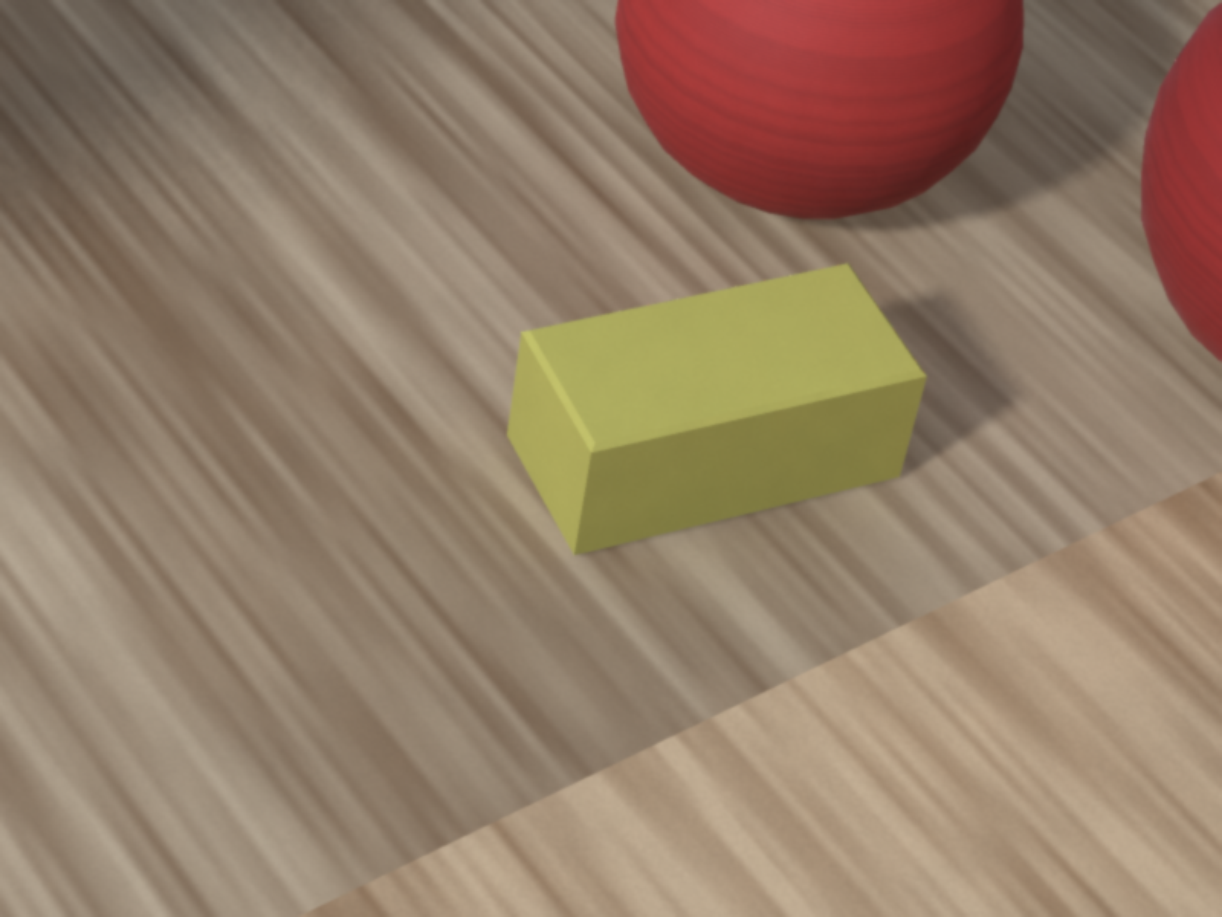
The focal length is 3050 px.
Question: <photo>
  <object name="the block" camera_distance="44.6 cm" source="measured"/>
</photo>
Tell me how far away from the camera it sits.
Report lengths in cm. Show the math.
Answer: Distance from the camera: about 44.6 cm (from the question)
No estimate is needed, so the answer is 44.6 cm.
